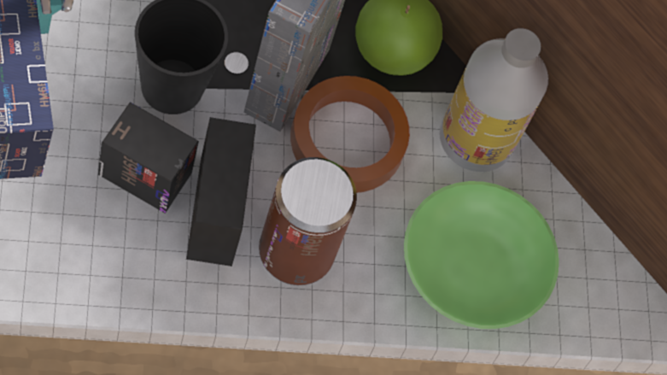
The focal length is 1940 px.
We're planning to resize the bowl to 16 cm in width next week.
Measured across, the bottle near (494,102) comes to 7 cm.
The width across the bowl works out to 13 cm.
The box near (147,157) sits 161 cm from the camera.
